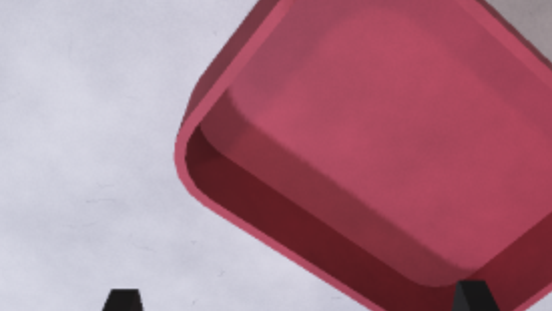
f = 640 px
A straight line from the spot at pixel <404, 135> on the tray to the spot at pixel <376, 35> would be 4.5 centimetres long.
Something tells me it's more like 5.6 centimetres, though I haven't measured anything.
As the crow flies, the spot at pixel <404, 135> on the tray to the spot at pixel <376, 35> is 4.5 centimetres.
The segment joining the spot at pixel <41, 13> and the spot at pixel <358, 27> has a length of 12 centimetres.
